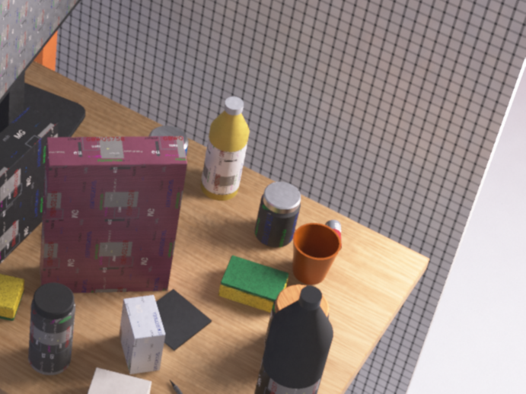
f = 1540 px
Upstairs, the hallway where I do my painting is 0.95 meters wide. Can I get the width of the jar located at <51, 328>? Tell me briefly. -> Close to 0.06 meters.
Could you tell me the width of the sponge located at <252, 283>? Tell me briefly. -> Something like 0.09 meters.
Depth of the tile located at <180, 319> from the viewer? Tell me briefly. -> 2.41 meters.
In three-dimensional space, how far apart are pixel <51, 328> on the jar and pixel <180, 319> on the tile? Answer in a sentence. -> It's about 0.26 meters.
